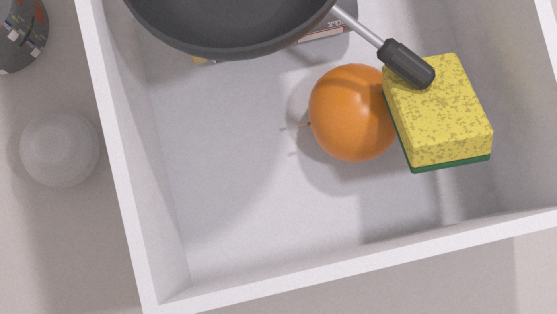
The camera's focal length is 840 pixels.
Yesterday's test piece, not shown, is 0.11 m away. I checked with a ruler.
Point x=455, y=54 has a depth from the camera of 0.66 m.
